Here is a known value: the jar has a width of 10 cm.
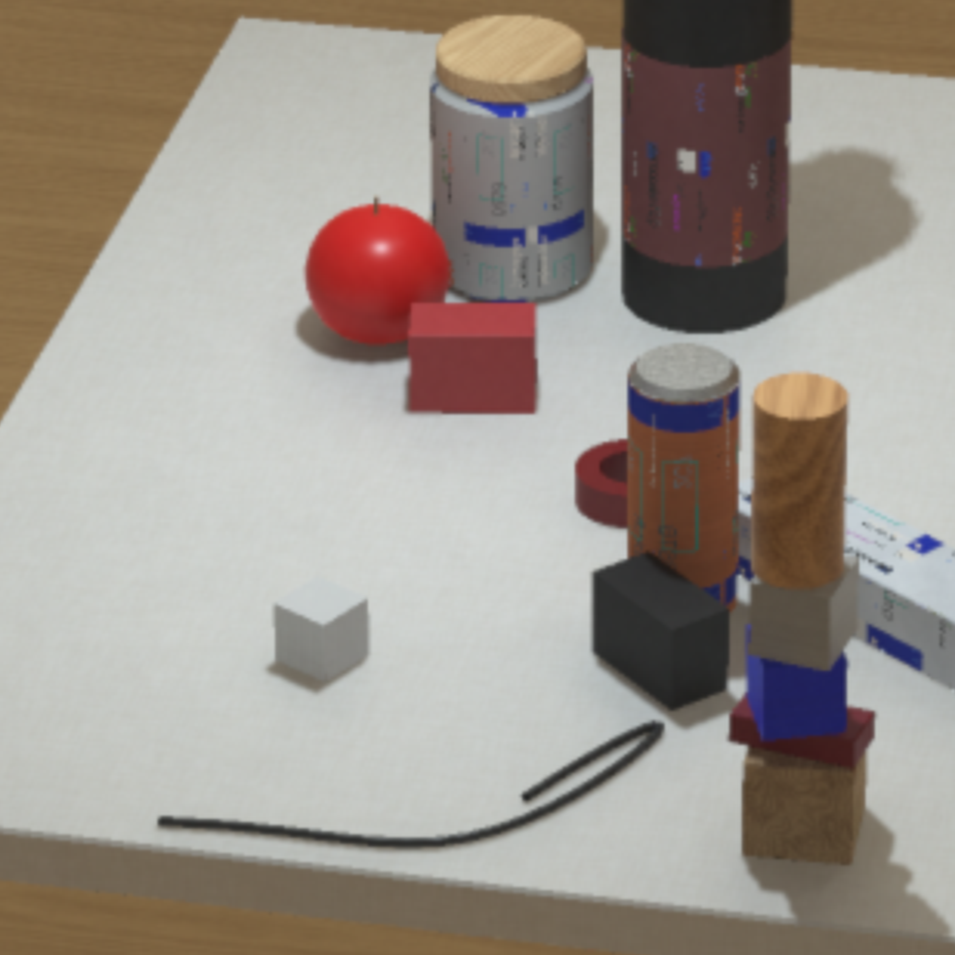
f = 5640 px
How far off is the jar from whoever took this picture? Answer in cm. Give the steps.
Real size ≈ 10.0 cm, as given
Opposite edges: (431, 159), (591, 159)
Size in the image = 591 − 431 = 160 px
Distance from the camera = focal length × real size / size in the image = 5640 × 10.0 / 160 = 352.5 cm
